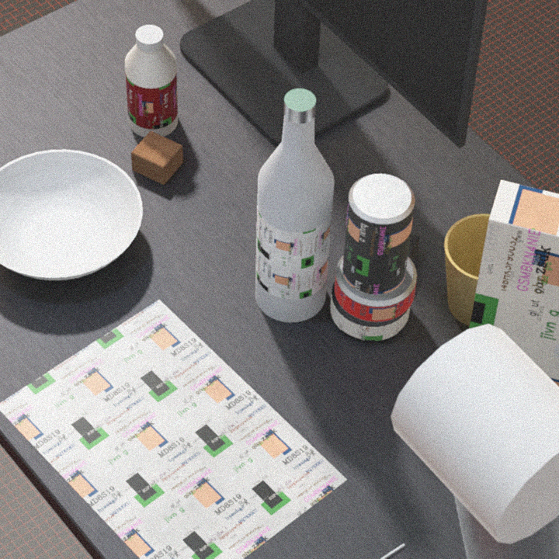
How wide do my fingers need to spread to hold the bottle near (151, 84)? around 0.06 meters
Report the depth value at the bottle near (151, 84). around 1.96 meters
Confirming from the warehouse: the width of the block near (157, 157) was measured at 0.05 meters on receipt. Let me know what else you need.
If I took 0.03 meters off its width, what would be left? 0.02 meters
